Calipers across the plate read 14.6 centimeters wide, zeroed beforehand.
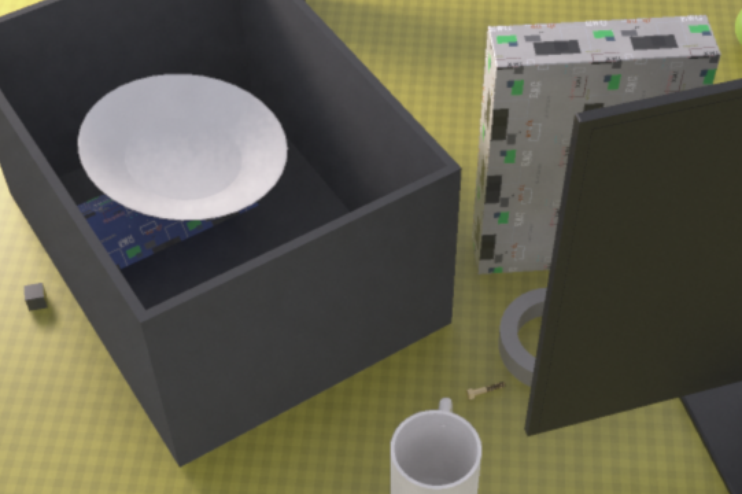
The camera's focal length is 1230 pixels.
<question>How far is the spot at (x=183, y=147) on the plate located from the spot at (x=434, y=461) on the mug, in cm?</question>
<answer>29.5 centimeters</answer>
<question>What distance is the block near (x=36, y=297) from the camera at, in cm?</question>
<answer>90.8 centimeters</answer>
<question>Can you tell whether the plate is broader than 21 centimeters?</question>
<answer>No</answer>
